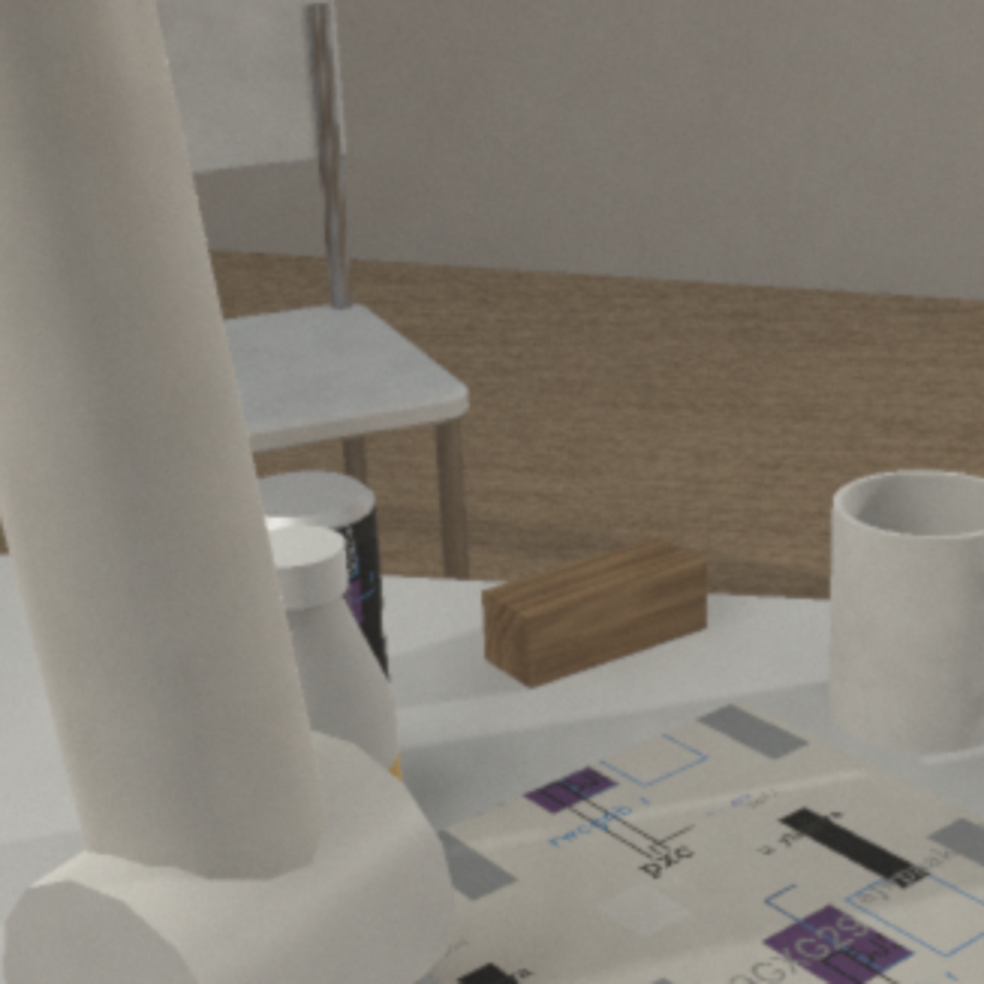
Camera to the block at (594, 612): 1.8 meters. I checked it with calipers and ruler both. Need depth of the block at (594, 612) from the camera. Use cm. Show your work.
Distance from the camera ≈ 180.0 cm (given)
Answer: 180.0 cm
